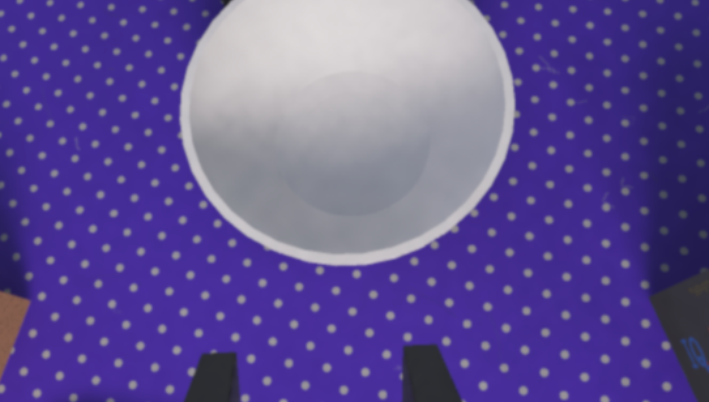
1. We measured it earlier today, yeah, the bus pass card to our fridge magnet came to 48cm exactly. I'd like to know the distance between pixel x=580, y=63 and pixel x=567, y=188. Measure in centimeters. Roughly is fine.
5
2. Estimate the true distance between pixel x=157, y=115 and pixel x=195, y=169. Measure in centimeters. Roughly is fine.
7
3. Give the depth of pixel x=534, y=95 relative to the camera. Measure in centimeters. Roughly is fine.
30
